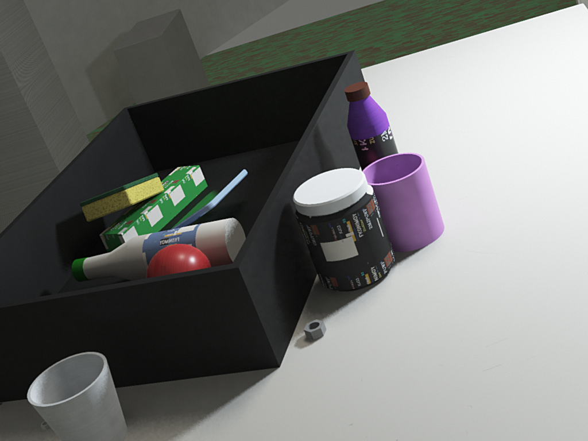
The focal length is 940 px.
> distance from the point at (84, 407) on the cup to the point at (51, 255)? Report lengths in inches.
17.3 inches
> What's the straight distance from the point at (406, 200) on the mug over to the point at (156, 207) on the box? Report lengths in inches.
17.4 inches
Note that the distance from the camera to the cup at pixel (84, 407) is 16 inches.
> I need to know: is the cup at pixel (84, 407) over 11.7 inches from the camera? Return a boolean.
true
